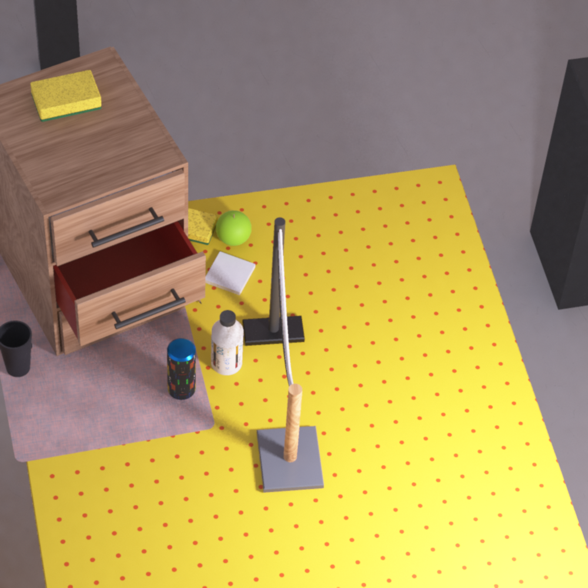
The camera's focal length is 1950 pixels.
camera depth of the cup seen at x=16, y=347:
3.59 m
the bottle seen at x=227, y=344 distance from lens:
3.62 m
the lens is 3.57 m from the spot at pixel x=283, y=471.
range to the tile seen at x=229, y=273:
3.84 m
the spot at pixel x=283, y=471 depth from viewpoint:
3.57 m
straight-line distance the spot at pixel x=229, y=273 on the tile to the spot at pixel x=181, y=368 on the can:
0.33 m
